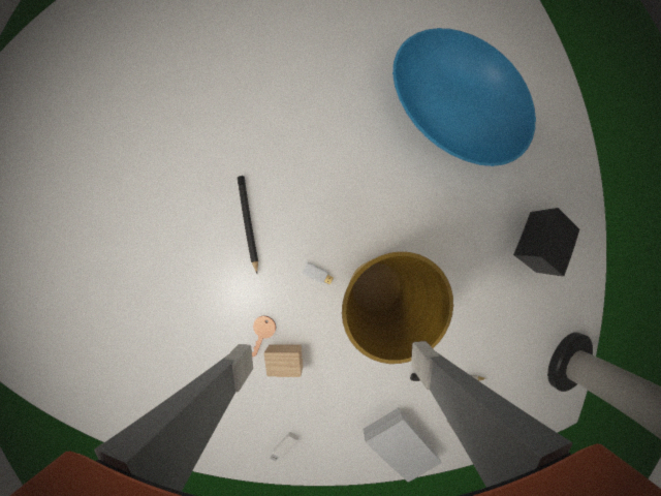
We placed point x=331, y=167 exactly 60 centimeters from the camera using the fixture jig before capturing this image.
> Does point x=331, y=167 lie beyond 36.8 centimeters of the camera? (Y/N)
Y
